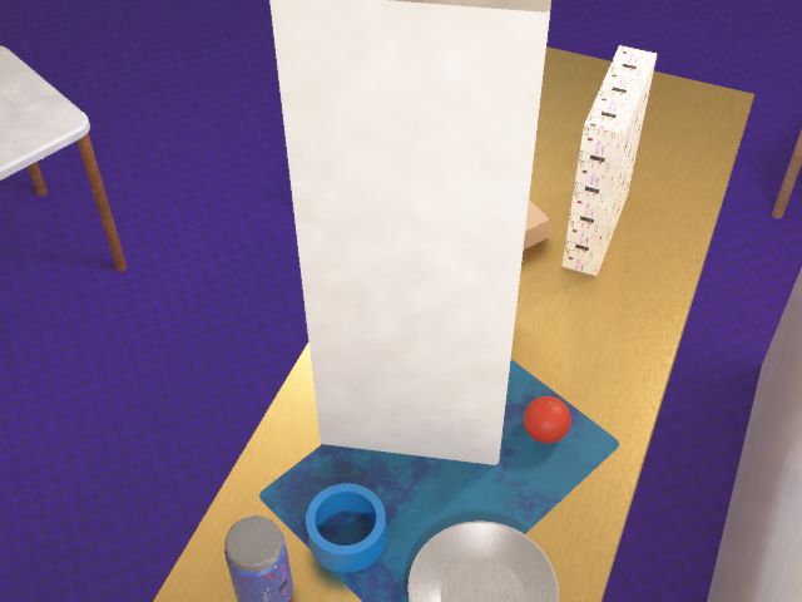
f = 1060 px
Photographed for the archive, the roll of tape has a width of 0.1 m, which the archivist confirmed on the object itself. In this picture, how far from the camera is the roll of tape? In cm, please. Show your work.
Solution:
Actual size ≈ 10.0 cm (from the question)
Edges: (307, 528), (385, 528)
Size in pixels = 385 − 307 = 78 px
Depth = focal length × actual size / size in pixels = 1060 × 10.0 / 78 = 135.9 cm
